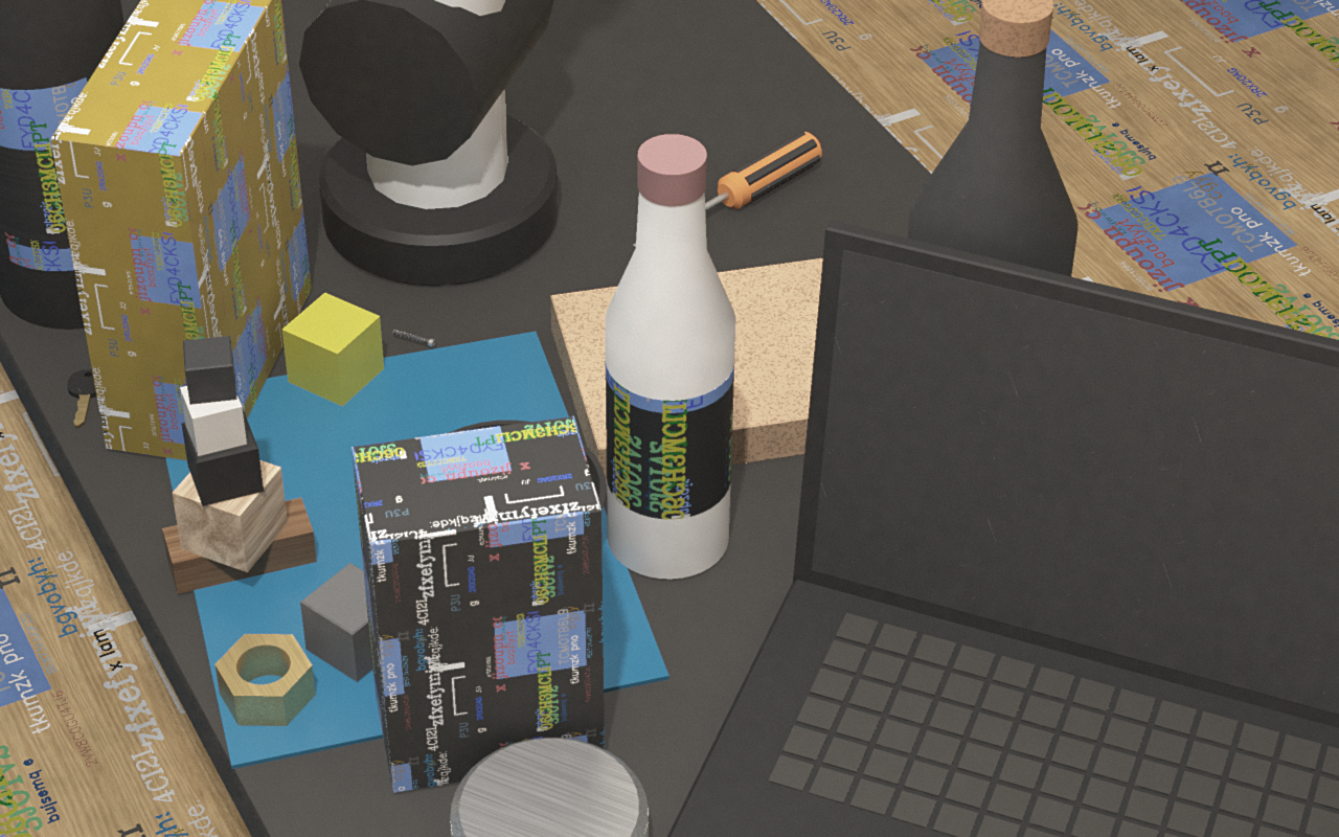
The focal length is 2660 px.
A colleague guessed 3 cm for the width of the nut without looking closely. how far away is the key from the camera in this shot 139 cm
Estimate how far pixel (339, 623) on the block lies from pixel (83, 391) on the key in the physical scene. 25 cm
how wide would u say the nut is 4 cm
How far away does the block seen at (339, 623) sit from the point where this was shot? 122 cm
